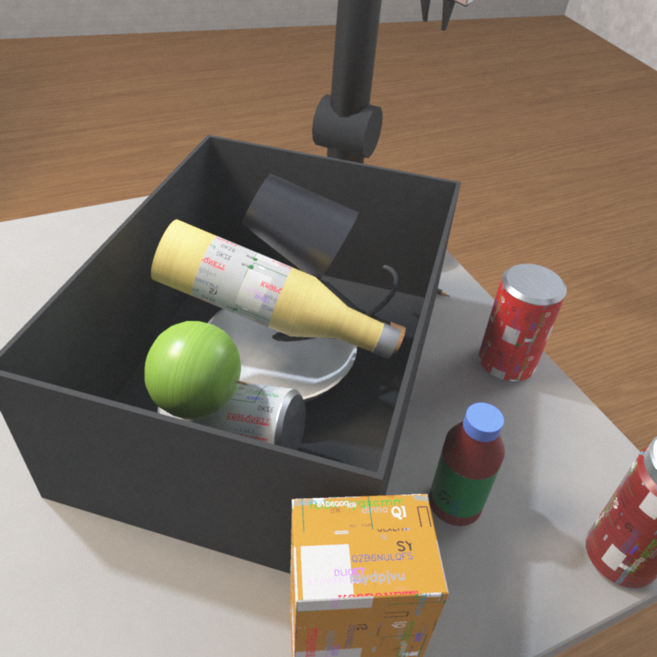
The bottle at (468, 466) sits 52 centimetres from the camera.
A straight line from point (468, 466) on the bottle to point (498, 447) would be 3 centimetres long.
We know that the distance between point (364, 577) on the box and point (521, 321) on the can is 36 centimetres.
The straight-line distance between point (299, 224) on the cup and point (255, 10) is 341 centimetres.
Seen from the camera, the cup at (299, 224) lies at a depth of 60 centimetres.
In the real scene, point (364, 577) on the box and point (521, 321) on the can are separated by 36 centimetres, point to point.
